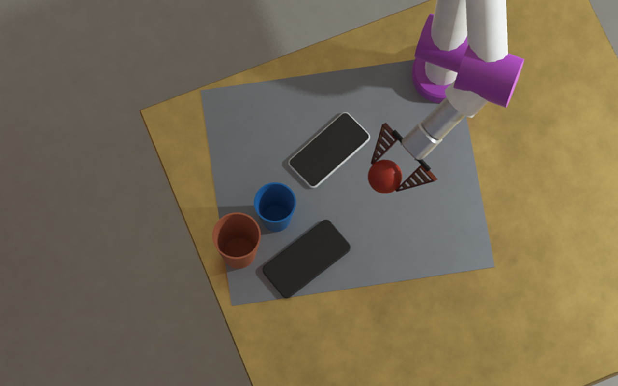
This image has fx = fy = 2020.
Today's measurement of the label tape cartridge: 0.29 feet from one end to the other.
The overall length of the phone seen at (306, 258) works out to 0.5 feet.
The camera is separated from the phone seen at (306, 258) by 11.8 feet.
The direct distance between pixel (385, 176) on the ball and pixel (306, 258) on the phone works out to 1.1 feet.
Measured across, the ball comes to 0.2 feet.
